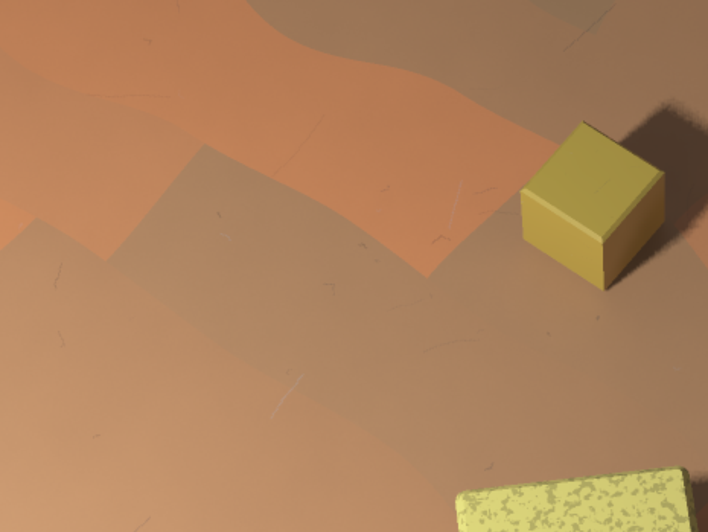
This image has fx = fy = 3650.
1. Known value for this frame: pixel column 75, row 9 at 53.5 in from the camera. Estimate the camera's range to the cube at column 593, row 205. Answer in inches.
49.6 in from the camera.
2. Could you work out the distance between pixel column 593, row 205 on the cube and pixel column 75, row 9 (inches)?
Straight line: 8.8 in.
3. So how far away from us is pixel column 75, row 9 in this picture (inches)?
The depth is 53.5 in.
